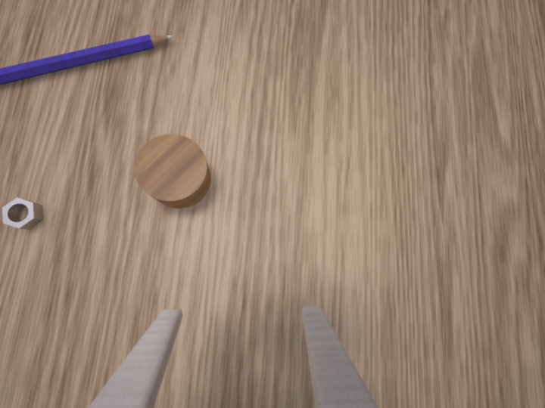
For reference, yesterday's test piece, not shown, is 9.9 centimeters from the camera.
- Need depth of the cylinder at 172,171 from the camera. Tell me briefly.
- About 15.8 centimeters.
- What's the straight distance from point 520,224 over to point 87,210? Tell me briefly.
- That's roughly 30.5 centimeters.
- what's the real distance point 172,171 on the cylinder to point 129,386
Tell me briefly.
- I get 11 centimeters.
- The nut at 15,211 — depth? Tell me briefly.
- Close to 16.3 centimeters.
